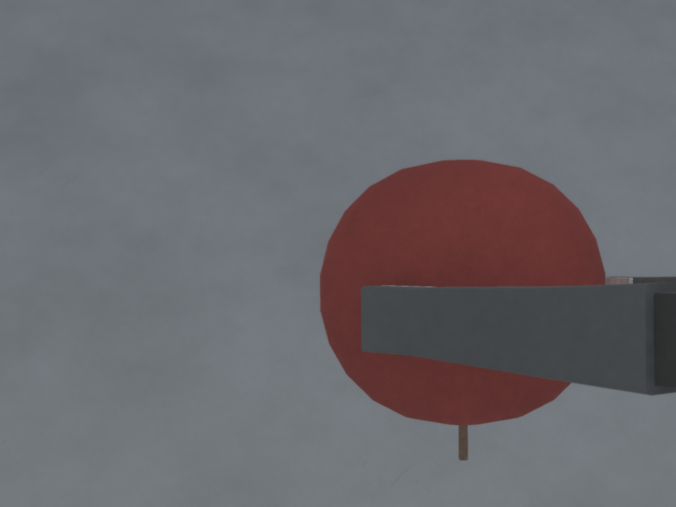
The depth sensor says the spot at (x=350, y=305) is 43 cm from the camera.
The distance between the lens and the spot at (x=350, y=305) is 43 cm.
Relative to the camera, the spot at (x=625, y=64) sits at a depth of 94 cm.
